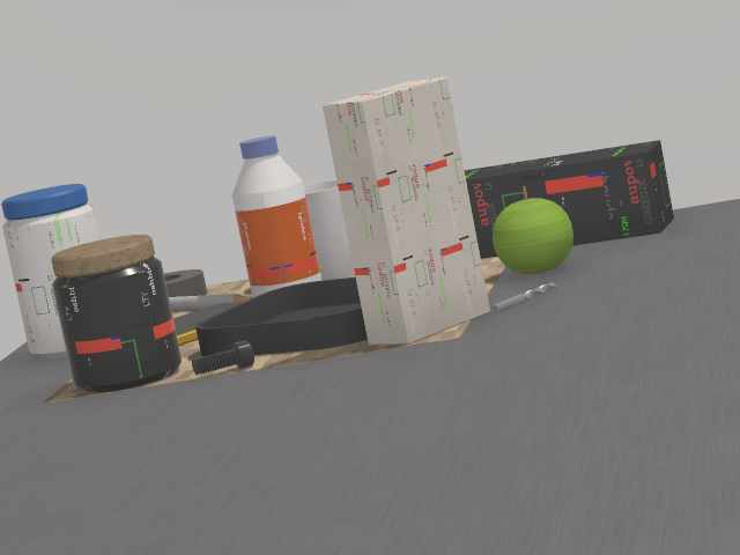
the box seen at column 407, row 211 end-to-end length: 17 cm
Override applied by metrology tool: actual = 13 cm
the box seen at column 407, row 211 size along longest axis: 13 cm
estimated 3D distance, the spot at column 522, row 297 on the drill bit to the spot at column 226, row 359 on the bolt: 16 cm
